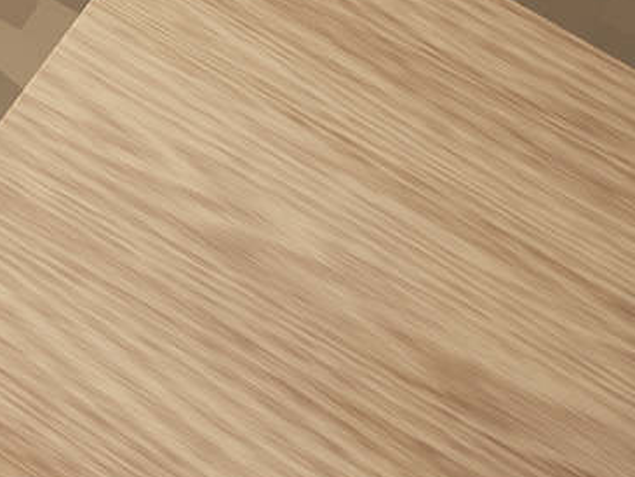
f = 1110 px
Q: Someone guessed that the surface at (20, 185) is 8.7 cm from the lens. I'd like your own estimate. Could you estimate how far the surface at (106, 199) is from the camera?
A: 47.8 cm
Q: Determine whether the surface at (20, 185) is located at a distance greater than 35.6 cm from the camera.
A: Yep
